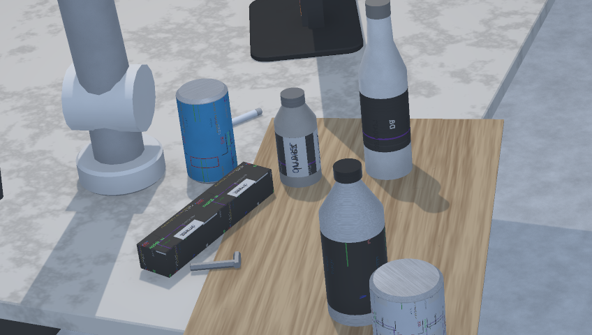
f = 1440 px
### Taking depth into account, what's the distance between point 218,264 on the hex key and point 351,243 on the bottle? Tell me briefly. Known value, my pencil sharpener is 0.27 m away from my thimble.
Roughly 0.23 m in a straight line.

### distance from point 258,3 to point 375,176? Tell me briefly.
0.59 m or so.

